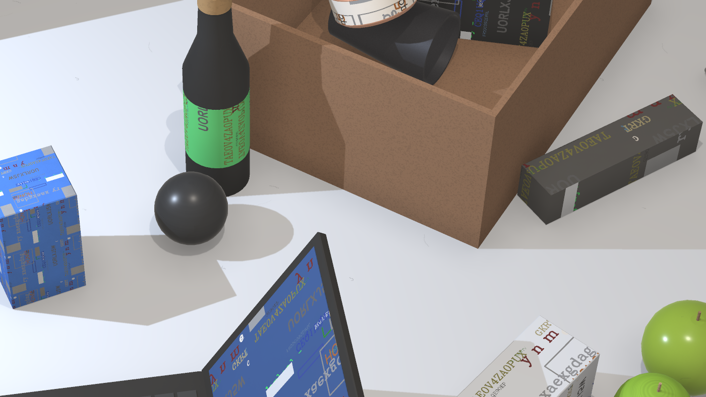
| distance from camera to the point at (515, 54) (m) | 1.9 |
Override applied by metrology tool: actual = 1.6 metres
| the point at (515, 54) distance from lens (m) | 1.6 |
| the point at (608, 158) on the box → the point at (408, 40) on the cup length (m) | 0.2 |
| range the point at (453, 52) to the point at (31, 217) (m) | 0.4 |
